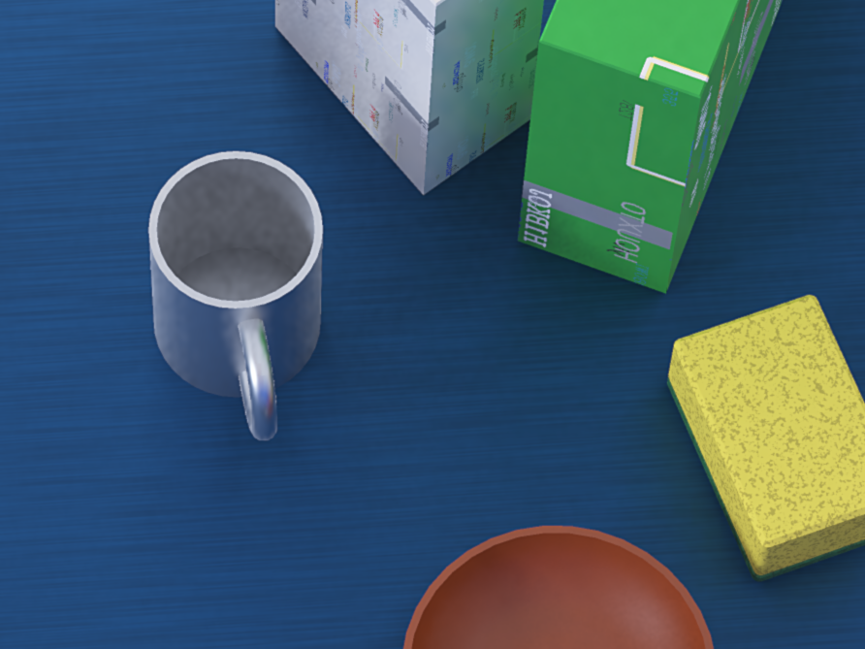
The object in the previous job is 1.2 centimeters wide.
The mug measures 7 centimeters across.
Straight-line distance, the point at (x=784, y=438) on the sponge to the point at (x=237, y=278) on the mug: 23 centimeters.
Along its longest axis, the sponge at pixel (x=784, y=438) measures 10 centimeters.
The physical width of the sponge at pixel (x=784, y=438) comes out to 7 centimeters.
